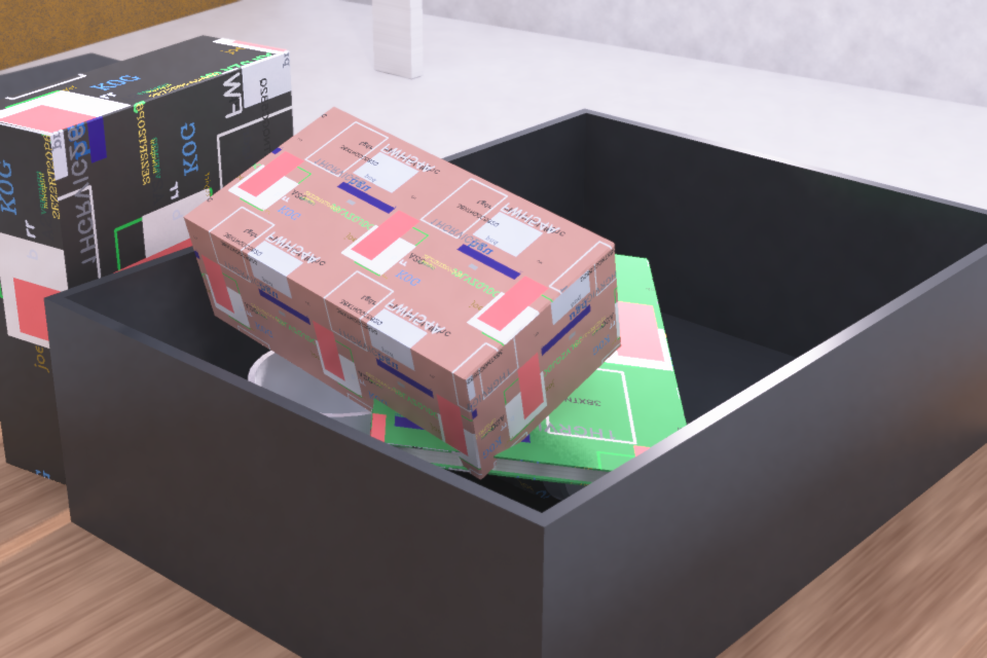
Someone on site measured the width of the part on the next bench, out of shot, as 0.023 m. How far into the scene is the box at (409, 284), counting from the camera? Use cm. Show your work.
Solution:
Actual size ≈ 11.4 cm
Opposite edges: (336, 389), (469, 173)
Size in the image = √((469 − 336)² + (389 − 173)²) = 254 px
Focal length ≈ 1620 px
Distance from the camera = focal length × actual size ÷ size in the image = 1620 × 11.4 ÷ 254 = 72.7 cm
